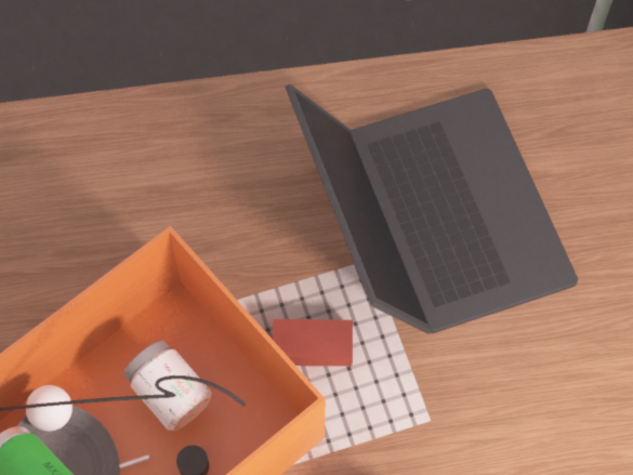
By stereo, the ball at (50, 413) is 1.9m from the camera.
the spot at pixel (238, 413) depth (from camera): 2.04m.
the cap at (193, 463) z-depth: 1.97m.
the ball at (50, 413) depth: 1.9m.
